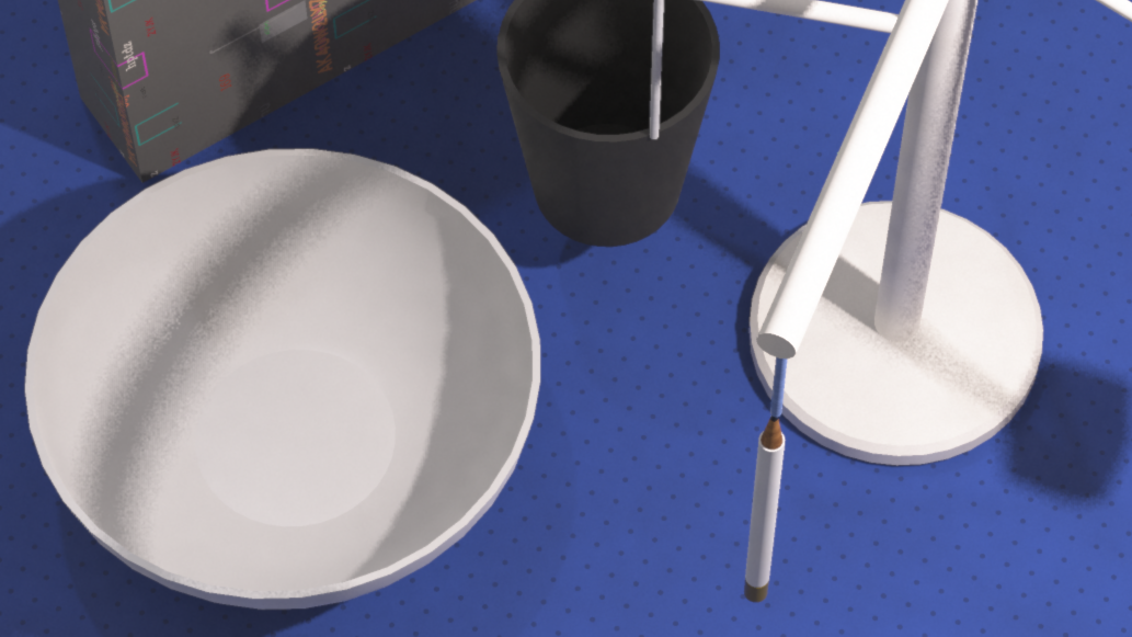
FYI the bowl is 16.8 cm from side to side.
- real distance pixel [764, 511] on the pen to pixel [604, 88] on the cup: 23 cm
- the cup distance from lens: 114.1 cm
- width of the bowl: 16.8 cm
